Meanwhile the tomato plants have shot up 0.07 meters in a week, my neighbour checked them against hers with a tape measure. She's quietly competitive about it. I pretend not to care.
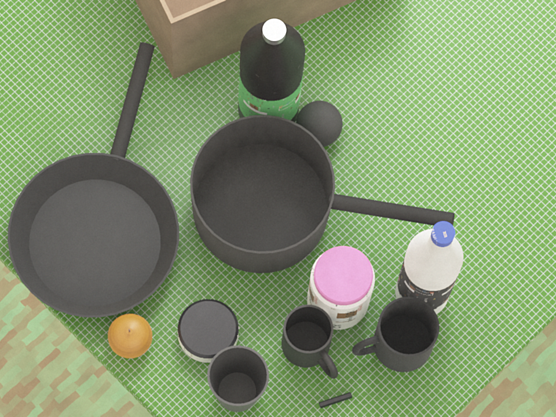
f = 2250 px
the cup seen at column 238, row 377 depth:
3.12 meters.
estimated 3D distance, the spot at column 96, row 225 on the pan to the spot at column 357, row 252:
0.39 meters.
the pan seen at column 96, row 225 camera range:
3.18 meters.
